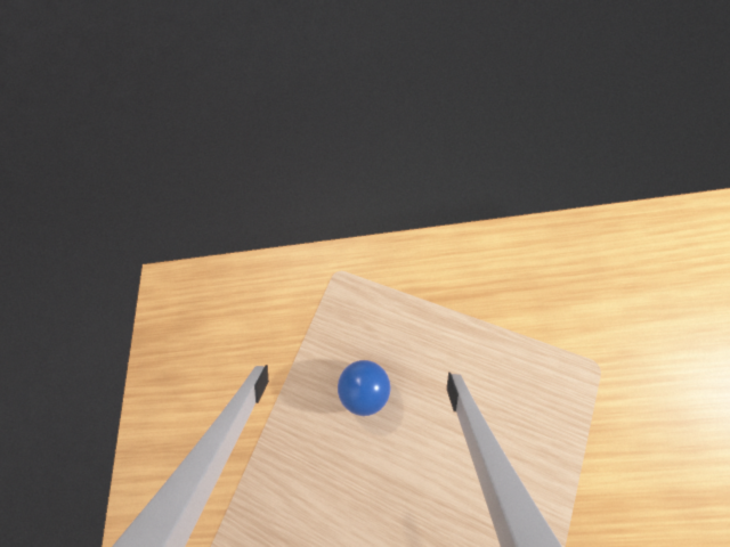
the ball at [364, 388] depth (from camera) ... 27cm
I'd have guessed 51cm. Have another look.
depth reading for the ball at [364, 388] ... 27cm
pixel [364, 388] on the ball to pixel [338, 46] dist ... 169.8cm
